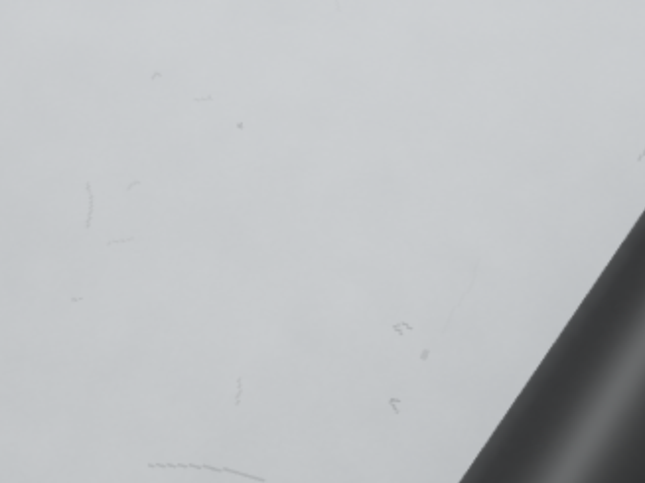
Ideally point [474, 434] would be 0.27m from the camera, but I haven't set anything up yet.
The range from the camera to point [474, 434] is 0.22m.
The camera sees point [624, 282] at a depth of 0.2m.
